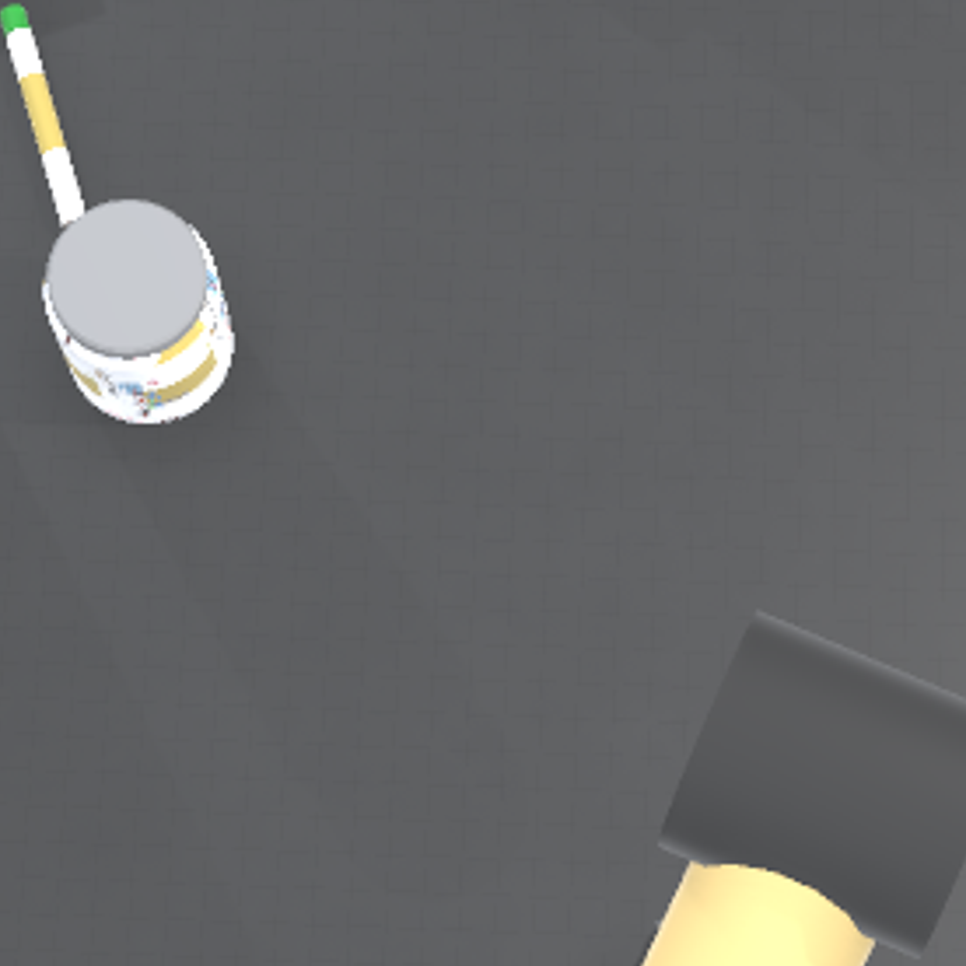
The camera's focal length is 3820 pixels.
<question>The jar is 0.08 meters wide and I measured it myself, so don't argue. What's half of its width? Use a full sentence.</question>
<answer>That comes to 0.04 meters.</answer>
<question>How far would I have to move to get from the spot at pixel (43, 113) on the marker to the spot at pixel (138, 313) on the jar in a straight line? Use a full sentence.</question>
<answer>Taking depth into account, the spot at pixel (43, 113) on the marker and the spot at pixel (138, 313) on the jar are 0.18 meters apart.</answer>
